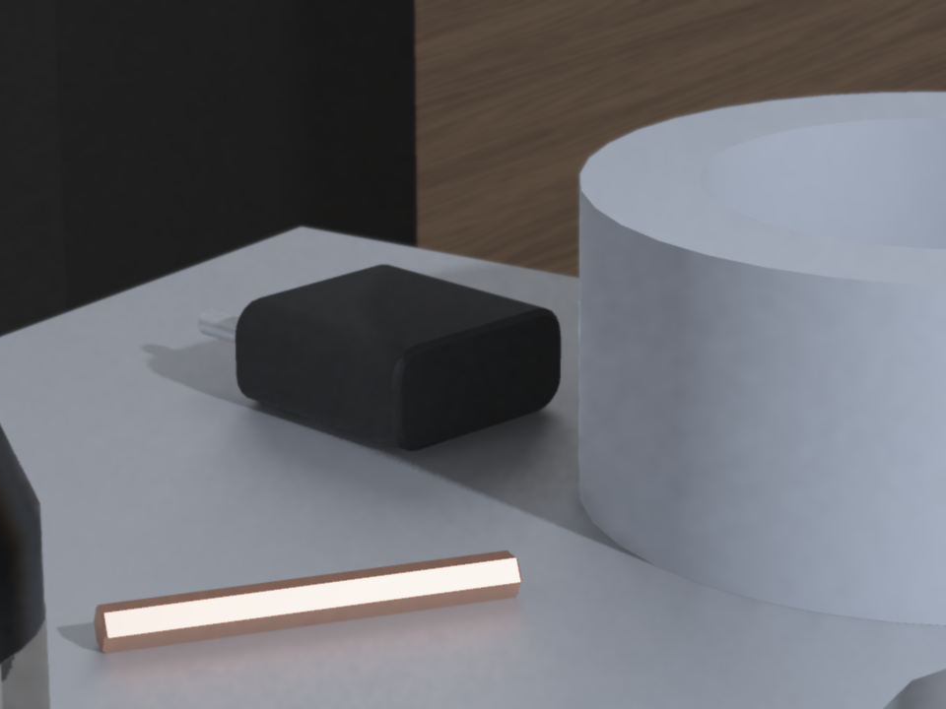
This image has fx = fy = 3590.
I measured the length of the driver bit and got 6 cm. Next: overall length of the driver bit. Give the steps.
Actual size ≈ 6.0 cm (your figure)
No estimate is needed, so the answer is 6.0 cm.
